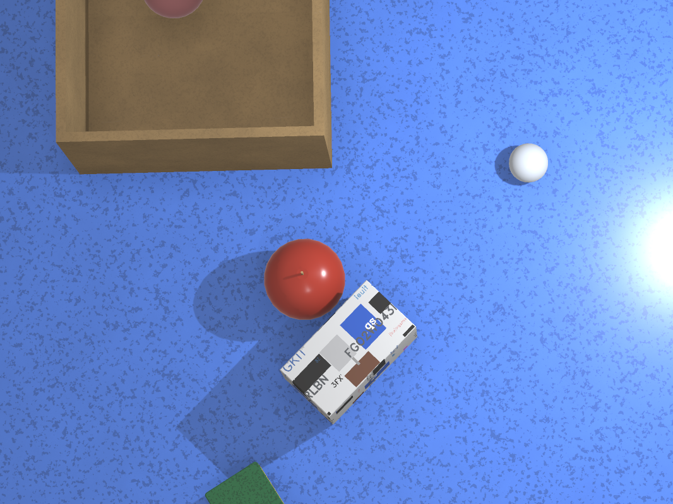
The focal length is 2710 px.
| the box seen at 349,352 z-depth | 8.8ft |
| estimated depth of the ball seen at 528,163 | 9ft |
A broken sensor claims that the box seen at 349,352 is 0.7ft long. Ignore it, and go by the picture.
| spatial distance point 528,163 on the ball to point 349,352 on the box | 0.9ft |
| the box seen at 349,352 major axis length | 0.4ft |
